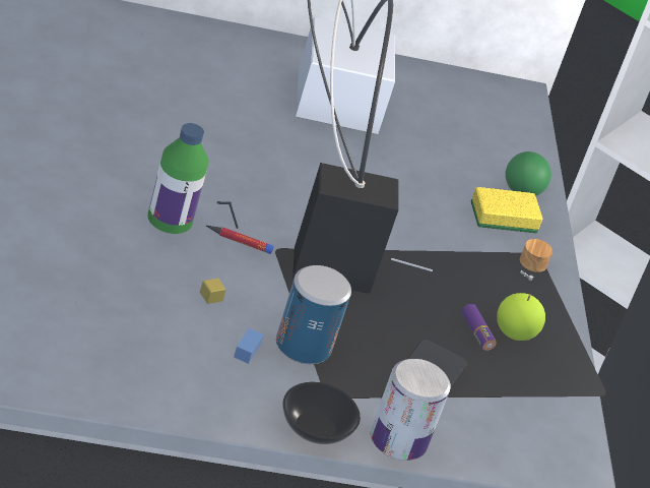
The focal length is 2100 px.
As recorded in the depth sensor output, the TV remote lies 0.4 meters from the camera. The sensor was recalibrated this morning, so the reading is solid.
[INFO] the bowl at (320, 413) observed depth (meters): 2.6
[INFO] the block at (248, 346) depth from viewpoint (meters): 2.6
